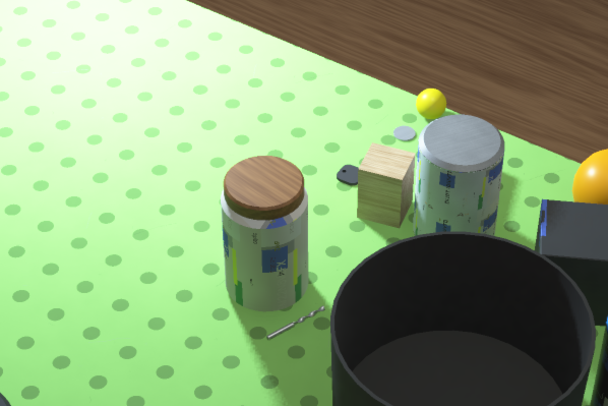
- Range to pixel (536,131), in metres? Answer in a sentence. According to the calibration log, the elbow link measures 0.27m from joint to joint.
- The camera is 2.51m from pixel (536,131).
